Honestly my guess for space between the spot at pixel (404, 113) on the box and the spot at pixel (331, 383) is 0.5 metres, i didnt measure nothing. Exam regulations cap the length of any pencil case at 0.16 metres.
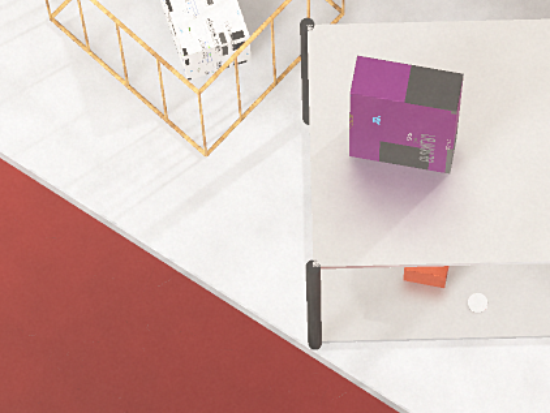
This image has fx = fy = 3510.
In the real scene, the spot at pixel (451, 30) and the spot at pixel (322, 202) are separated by 0.2 metres, point to point.
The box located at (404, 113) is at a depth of 3.1 metres.
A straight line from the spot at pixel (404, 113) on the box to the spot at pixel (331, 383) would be 1.4 metres long.
